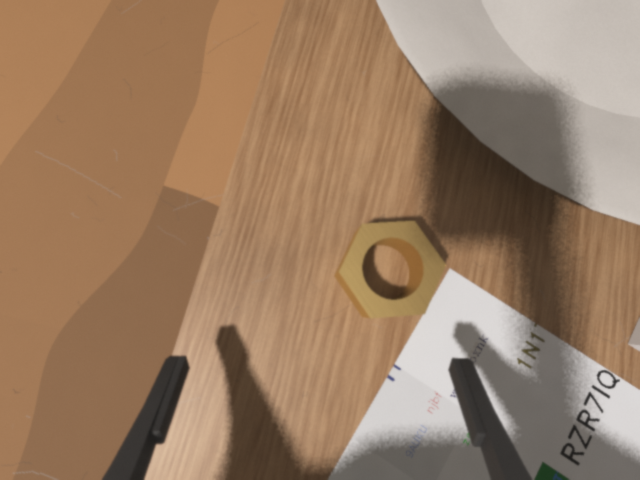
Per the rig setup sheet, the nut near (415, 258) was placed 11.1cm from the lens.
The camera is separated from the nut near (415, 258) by 11.1cm.
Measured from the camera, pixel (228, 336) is 11.3cm away.
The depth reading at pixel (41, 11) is 12.8cm.
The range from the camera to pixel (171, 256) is 11.7cm.
